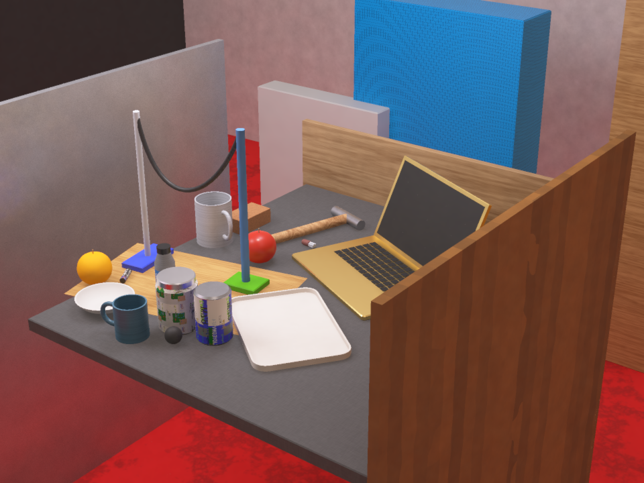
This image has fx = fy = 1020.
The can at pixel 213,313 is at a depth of 6.5 feet.
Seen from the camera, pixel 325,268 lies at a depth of 7.6 feet.
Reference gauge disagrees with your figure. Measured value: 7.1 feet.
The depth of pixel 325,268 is 7.1 feet.
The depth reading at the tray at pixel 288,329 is 6.4 feet.
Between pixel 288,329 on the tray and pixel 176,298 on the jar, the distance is 0.7 feet.
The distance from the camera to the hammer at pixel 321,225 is 7.7 feet.
